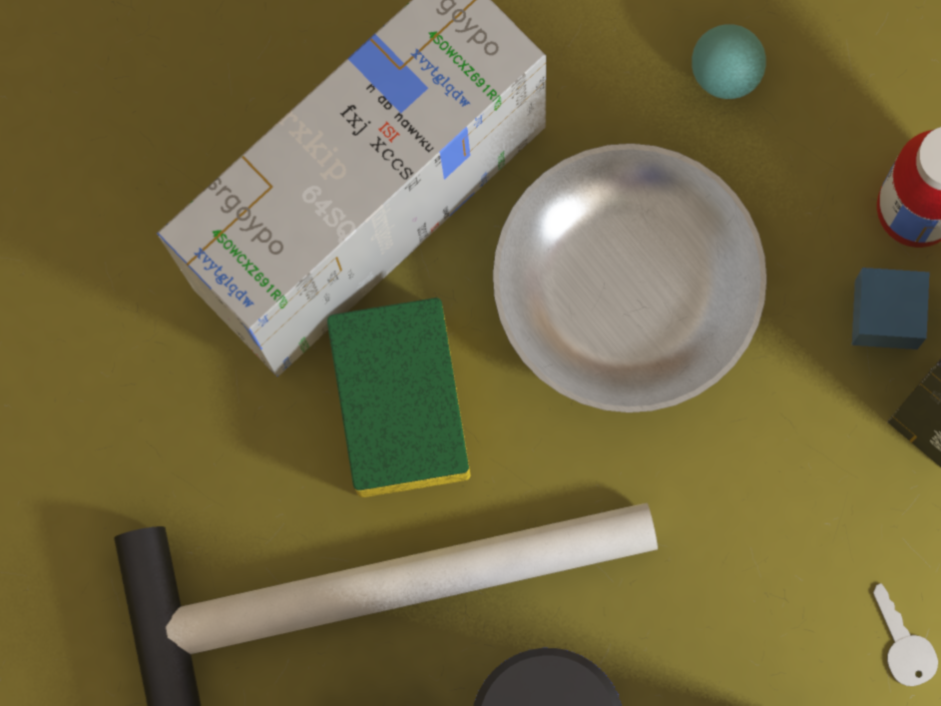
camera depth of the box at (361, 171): 1.36 m
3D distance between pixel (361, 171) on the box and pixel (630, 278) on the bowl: 0.2 m
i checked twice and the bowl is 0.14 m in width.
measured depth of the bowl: 1.47 m
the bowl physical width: 0.14 m
